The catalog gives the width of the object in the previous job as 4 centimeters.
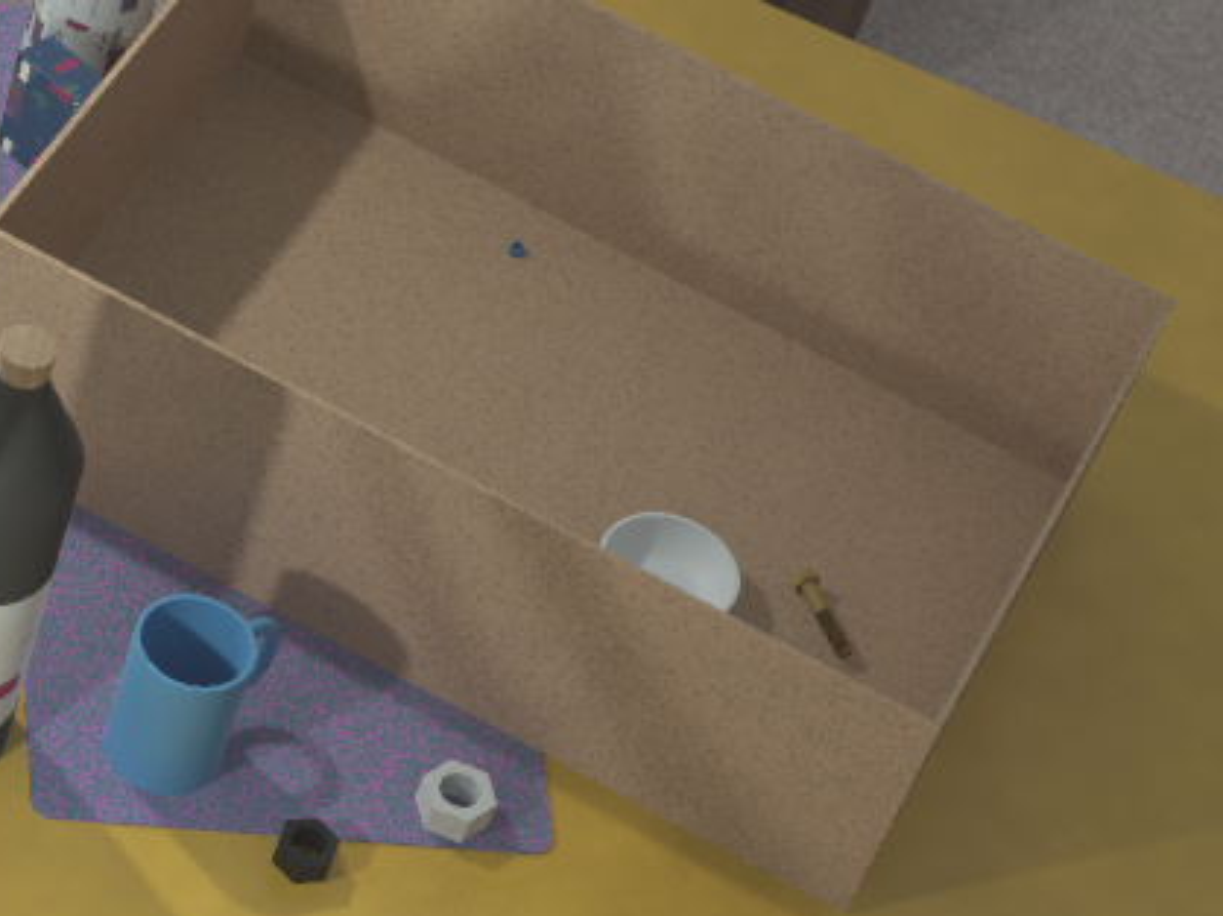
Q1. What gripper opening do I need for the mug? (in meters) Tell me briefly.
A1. 0.07 m or so.

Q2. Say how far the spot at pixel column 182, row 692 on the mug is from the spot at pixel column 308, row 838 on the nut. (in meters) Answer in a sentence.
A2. They're about 0.12 m apart.

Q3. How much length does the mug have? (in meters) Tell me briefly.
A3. 0.11 m or so.

